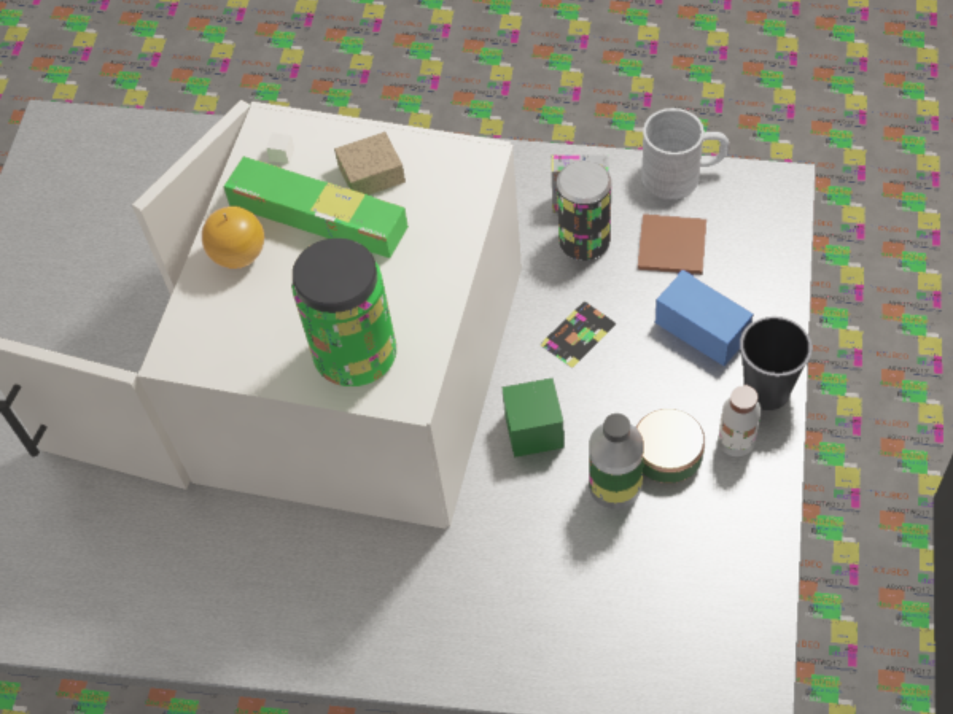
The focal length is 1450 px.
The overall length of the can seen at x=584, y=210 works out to 0.4 ft.
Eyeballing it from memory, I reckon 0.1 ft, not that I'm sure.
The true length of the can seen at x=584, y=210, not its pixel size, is 0.4 ft.
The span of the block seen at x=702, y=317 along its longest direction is 0.4 ft.
